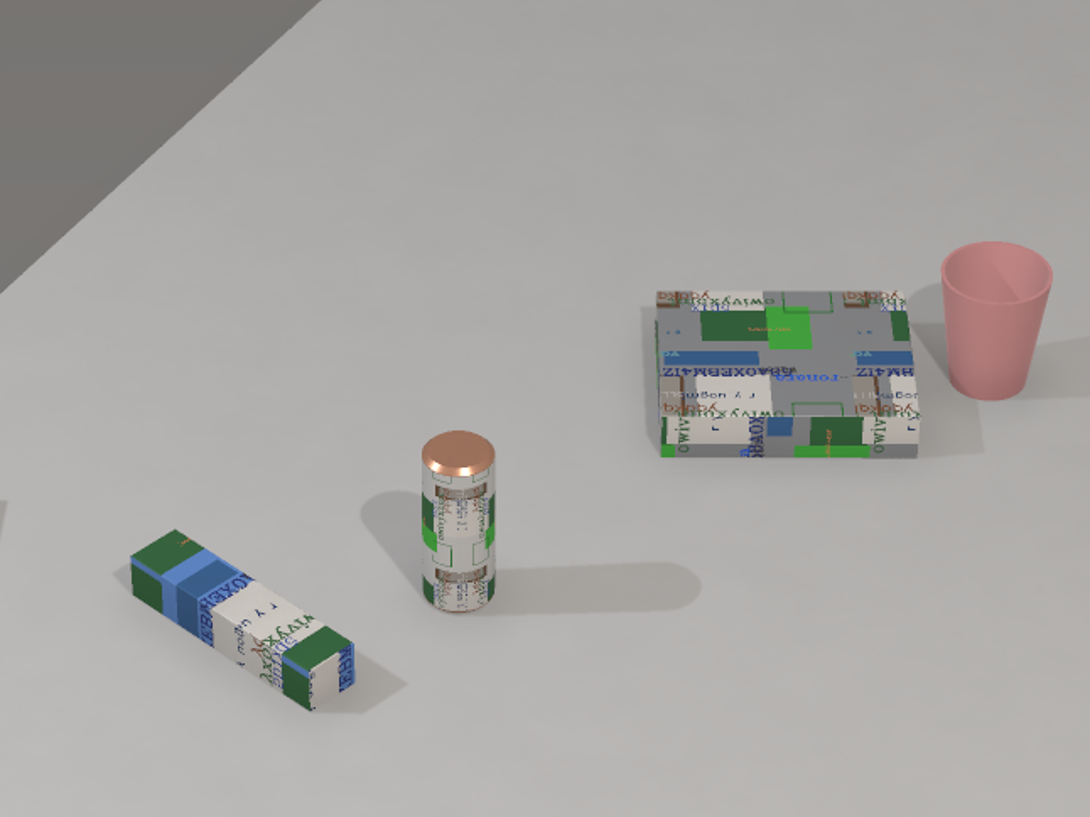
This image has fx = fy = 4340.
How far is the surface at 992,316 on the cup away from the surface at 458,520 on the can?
Measured point to point, the surface at 992,316 on the cup and the surface at 458,520 on the can are 48 cm apart.

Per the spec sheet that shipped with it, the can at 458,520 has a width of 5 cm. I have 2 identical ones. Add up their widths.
It works out to 10 cm.

